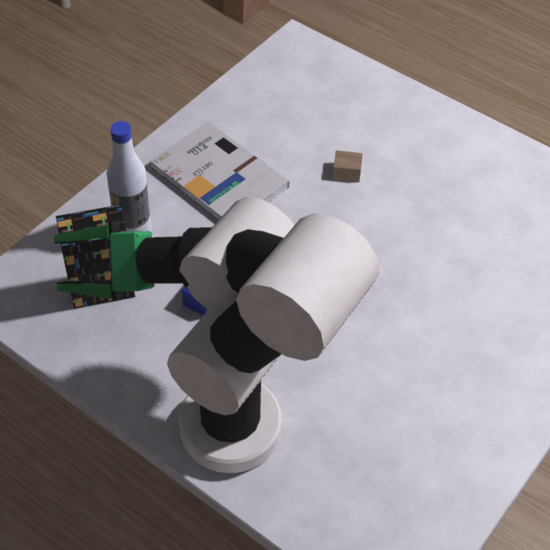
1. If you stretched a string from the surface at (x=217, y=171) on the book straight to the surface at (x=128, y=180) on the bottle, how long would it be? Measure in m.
0.2
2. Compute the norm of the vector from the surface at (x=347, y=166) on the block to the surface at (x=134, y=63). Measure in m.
1.5
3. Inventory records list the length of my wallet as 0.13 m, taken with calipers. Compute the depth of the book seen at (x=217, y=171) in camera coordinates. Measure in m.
1.8
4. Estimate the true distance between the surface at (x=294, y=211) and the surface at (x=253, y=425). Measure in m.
0.5
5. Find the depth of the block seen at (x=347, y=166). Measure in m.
1.8
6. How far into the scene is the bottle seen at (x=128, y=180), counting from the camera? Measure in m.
1.6
